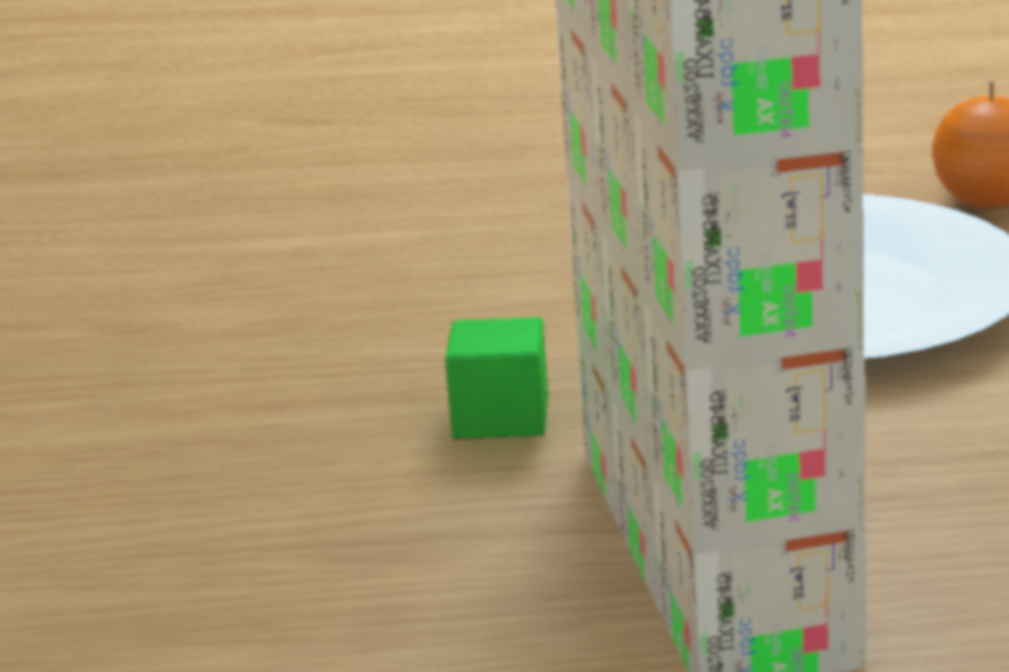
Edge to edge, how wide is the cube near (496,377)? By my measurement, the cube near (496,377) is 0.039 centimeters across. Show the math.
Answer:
0.039 centimeters can't be right, so I'll go by the picture.
Distance ≈ 95.6 cm
Edges: (447, 380), (546, 376)
Apparent span = √((546 − 447)² + (380 − 376)²) = 99 px
Focal length ≈ 2290 px
Real span = distance × apparent span ÷ focal length = 95.6 × 99 ÷ 2290 = 4.1 cm
